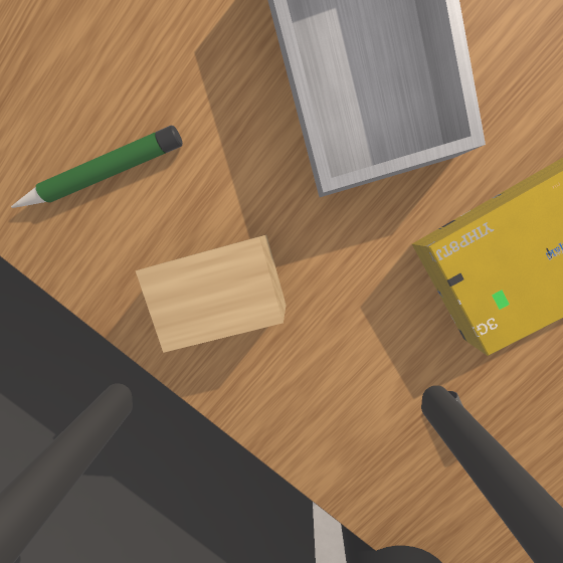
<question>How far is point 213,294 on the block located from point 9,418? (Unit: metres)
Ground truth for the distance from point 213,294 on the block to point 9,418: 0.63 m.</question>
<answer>0.63 m</answer>
